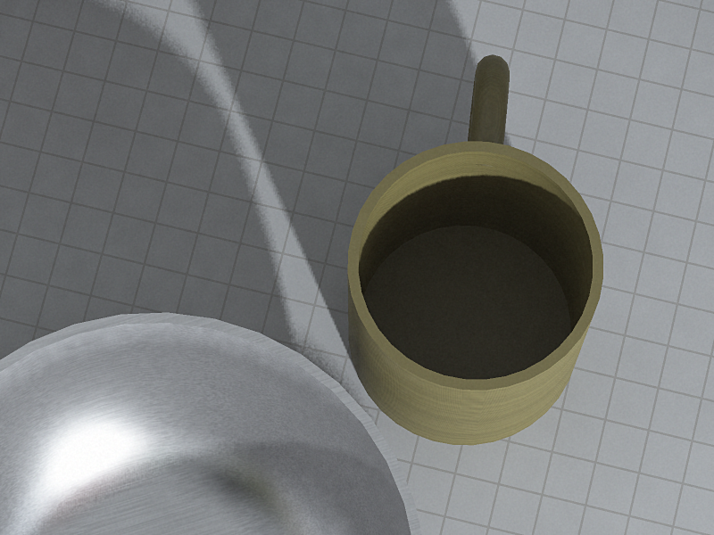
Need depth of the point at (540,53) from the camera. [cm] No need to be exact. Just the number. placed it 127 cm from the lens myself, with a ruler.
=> 127
